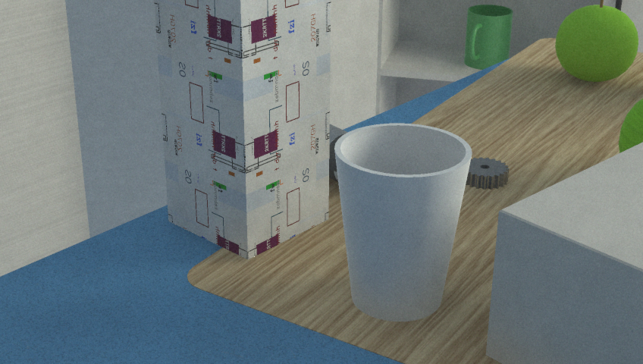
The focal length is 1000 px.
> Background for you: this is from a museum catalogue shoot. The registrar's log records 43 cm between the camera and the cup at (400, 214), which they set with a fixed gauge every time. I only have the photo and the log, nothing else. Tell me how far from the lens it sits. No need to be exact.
43 cm
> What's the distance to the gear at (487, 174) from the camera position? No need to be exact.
59 cm
